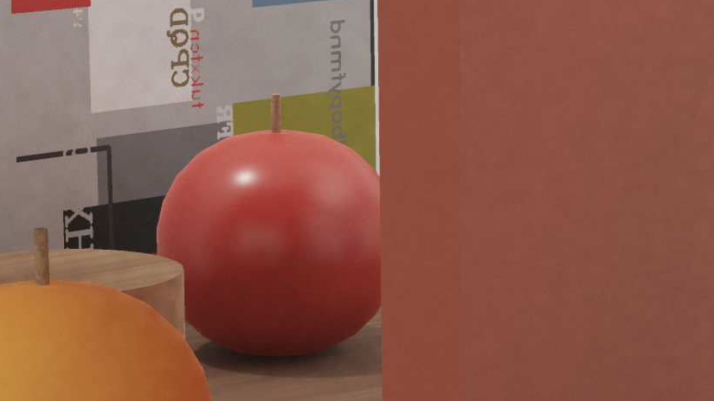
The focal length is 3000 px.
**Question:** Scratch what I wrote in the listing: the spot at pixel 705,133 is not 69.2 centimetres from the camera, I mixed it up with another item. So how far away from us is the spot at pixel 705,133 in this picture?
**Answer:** approximately 58.8 centimetres

